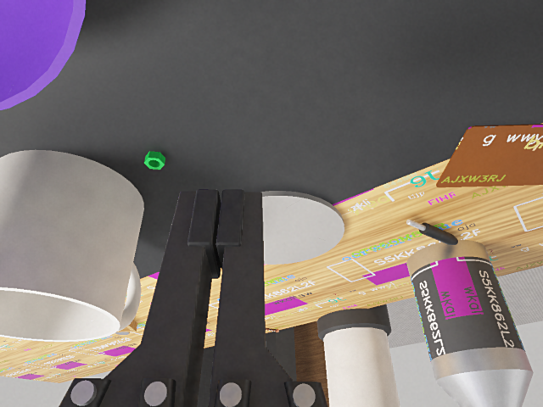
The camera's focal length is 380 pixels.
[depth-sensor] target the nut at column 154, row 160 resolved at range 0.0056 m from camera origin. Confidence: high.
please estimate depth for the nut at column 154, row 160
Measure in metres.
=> It looks closer to 0.22 m, so I'd double-check that 0.0056 m.
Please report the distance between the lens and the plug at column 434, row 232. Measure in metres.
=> Approximately 0.28 m.
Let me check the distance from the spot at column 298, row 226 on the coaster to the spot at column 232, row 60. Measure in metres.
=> Approximately 0.14 m.
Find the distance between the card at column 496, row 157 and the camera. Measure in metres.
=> Approximately 0.22 m.
